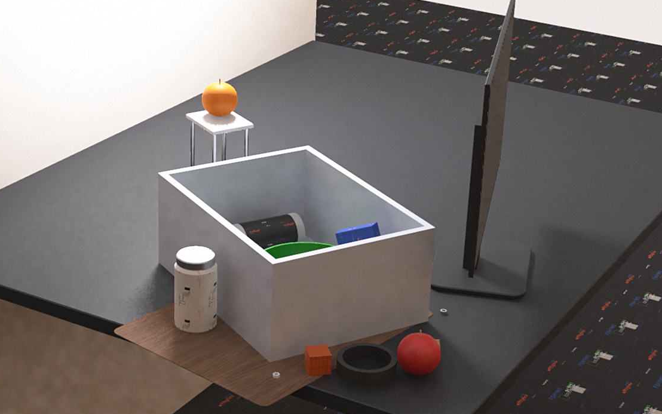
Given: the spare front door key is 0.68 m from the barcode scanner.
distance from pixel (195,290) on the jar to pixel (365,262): 0.27 m
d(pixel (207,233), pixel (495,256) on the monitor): 0.56 m
